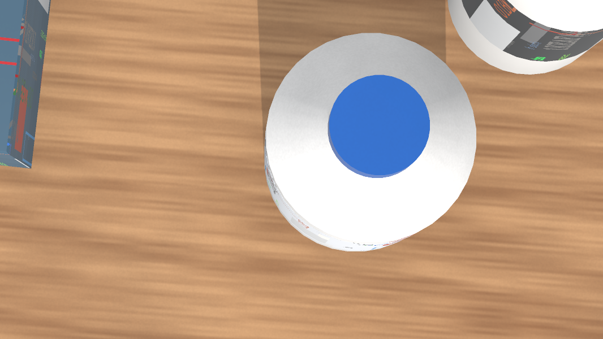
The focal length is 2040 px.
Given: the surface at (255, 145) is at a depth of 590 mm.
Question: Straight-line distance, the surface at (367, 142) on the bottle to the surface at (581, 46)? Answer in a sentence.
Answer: It comes to 87 mm.

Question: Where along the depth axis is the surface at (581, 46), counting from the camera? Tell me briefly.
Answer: 537 mm from the camera.

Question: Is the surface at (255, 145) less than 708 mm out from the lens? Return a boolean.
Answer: true

